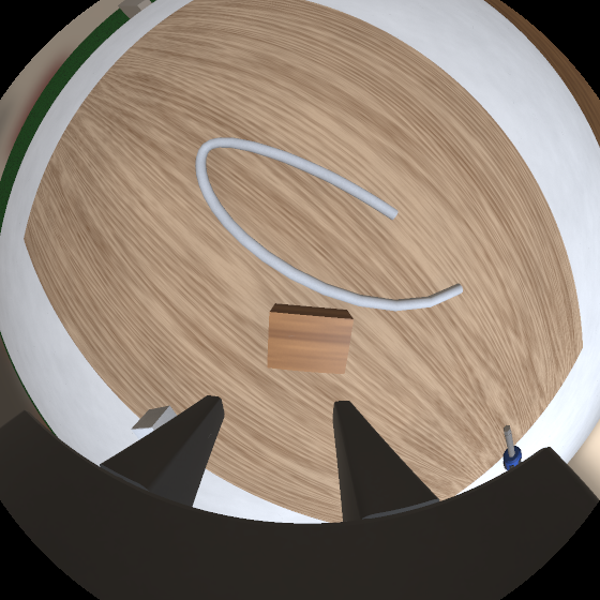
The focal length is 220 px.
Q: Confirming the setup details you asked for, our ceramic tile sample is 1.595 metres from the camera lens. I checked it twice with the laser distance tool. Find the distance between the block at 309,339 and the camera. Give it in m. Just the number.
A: 0.106
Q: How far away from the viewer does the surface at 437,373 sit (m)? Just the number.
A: 0.128
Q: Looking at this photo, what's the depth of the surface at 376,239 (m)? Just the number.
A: 0.113
